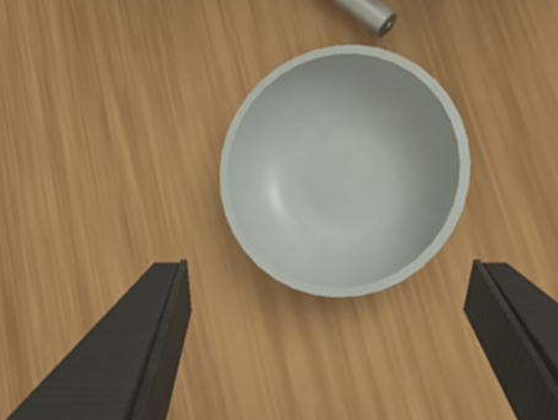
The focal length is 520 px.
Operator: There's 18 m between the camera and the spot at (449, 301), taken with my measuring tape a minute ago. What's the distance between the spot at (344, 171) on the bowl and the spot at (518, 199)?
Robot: 6.1 centimeters
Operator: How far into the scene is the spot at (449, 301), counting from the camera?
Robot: 18 m can't be right. It looks like about 18 centimeters.
